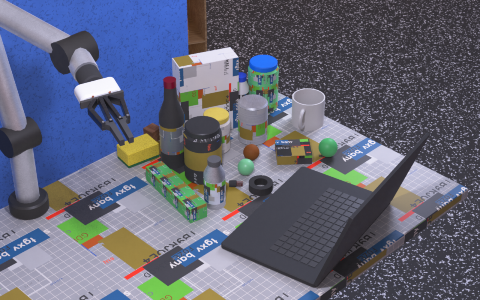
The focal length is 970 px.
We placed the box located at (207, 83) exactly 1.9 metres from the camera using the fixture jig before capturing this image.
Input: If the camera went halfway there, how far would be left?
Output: 0.95 metres
